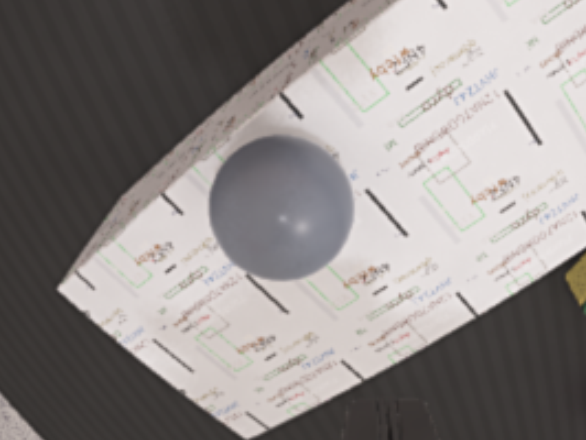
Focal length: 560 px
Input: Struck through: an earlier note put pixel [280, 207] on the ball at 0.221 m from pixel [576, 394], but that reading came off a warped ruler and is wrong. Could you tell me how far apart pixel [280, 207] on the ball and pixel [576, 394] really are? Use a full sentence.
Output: The straight-line distance between pixel [280, 207] on the ball and pixel [576, 394] is 0.304 m.
